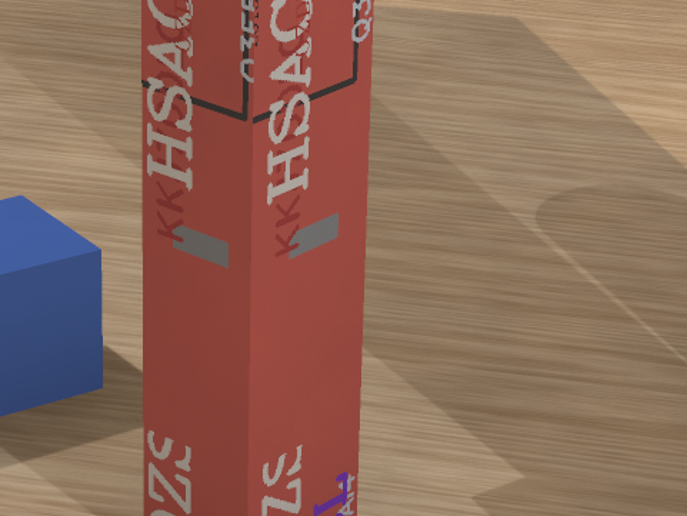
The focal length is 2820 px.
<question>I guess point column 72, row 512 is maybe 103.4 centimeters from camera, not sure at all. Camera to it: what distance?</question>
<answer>It's 79.5 centimeters away.</answer>
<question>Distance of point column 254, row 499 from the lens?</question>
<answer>Around 74.5 centimeters.</answer>
